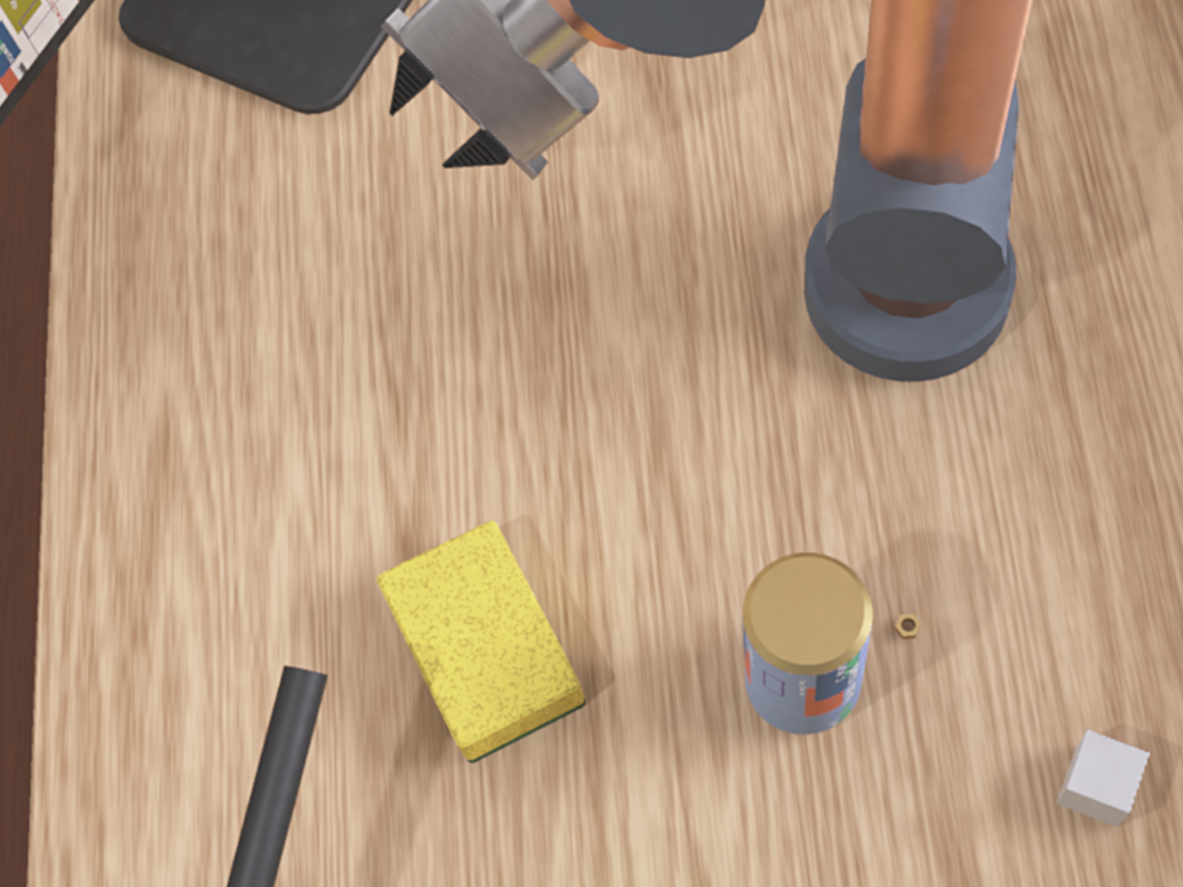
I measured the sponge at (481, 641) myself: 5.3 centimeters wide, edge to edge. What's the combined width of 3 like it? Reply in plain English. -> That would be 15.9 centimeters.
